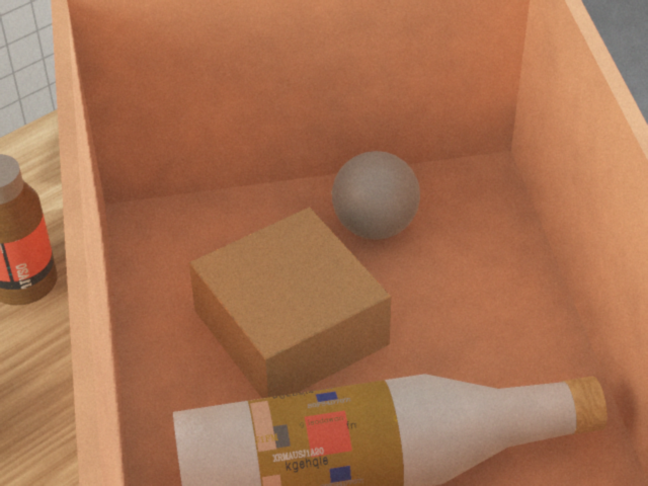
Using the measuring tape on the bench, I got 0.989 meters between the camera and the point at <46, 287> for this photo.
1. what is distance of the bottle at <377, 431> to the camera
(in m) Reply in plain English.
The bottle at <377, 431> has a depth from the camera of 0.817 meters.
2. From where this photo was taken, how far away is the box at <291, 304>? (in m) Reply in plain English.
The box at <291, 304> is at a depth of 0.907 meters.
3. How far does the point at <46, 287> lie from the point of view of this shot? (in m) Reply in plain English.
The camera sees the point at <46, 287> at a depth of 0.989 meters.
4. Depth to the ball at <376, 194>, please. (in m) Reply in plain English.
The distance from the camera to the ball at <376, 194> is 0.977 meters.
